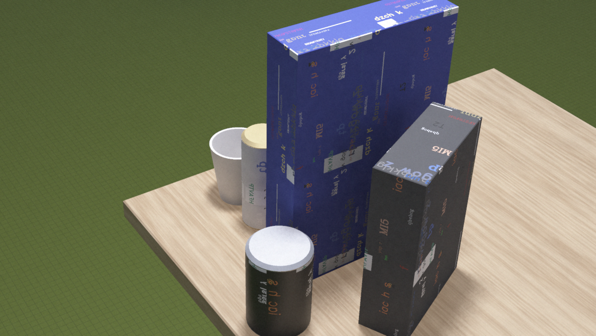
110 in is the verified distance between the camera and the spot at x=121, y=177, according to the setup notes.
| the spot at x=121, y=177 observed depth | 110 in |
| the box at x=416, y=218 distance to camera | 34.8 in |
